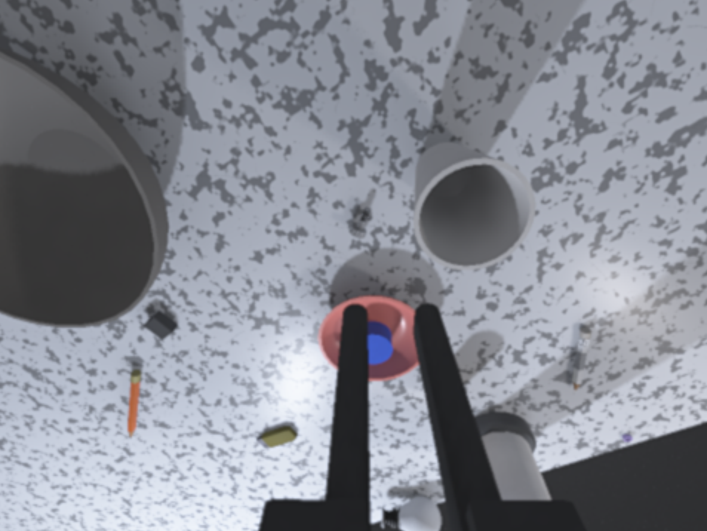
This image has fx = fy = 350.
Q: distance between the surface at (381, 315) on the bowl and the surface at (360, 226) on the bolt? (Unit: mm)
around 100mm
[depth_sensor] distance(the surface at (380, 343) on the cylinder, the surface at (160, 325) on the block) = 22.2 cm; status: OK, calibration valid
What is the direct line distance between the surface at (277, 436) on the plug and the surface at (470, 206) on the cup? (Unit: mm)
around 368mm
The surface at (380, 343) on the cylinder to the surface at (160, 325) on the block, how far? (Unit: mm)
222mm
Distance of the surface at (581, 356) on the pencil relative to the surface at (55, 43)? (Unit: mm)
around 515mm
